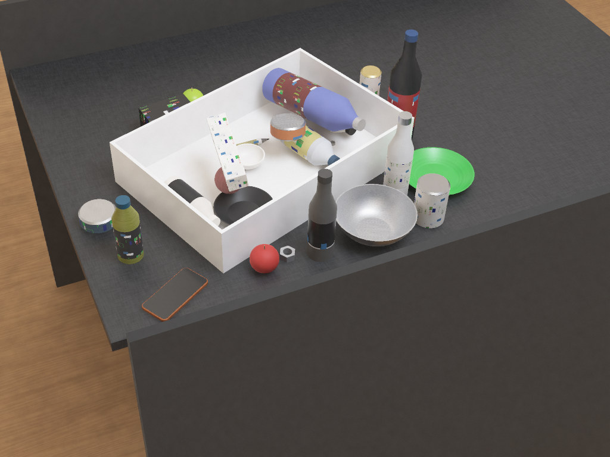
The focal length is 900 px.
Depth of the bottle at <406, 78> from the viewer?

2.14 m

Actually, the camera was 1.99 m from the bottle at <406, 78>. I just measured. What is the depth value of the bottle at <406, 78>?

1.99 m

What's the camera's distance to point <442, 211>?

1.88 m

